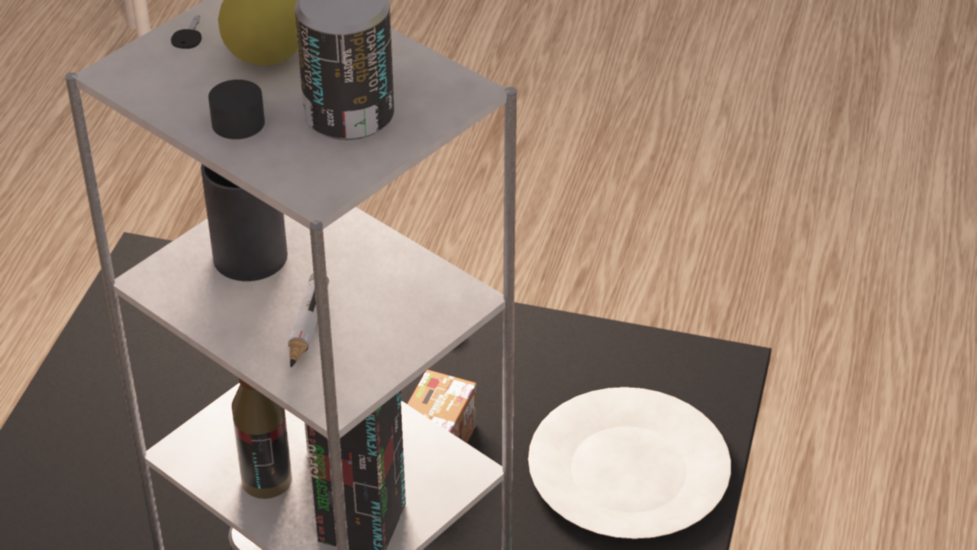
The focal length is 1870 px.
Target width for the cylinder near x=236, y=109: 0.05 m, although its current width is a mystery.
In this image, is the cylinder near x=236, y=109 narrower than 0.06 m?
yes
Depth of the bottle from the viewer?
Maybe 1.79 m.
